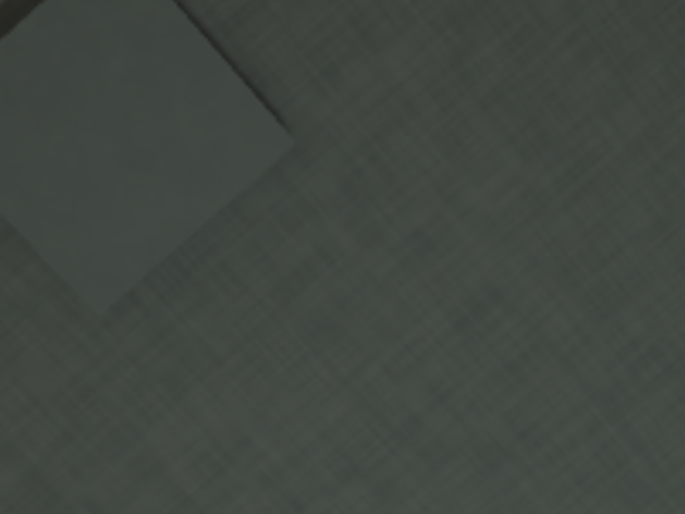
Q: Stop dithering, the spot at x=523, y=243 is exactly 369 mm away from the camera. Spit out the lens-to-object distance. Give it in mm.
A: 369 mm.
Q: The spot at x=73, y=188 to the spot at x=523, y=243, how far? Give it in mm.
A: ~133 mm.
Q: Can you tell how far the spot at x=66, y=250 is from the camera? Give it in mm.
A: ~335 mm.
